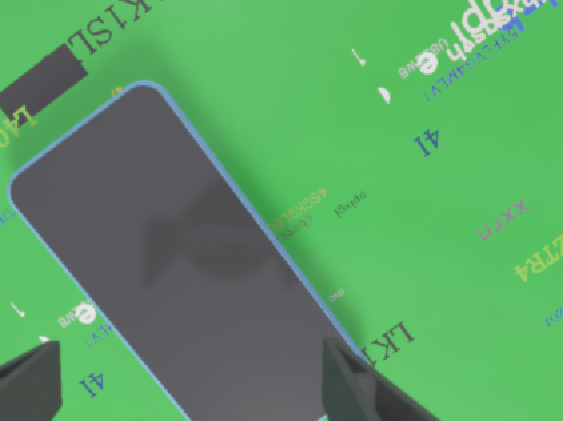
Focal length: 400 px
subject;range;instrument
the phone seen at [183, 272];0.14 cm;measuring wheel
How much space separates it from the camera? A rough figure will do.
0.14 cm can't be right. It looks like about 0.14 m.

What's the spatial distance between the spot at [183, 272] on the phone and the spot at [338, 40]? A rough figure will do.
0.1 m

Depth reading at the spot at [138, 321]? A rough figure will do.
0.14 m

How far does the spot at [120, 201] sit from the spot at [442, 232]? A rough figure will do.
0.12 m

